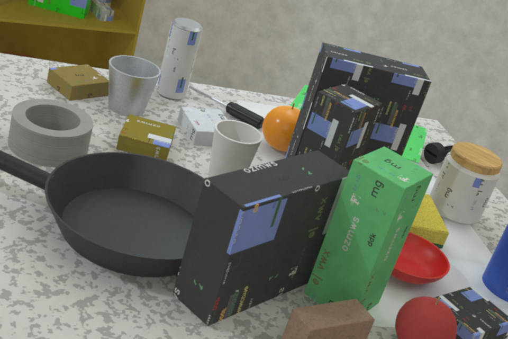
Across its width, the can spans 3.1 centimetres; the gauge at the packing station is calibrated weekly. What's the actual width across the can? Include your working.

True span ≈ 3.1 cm (from the question)
So the width is 3.1 cm.
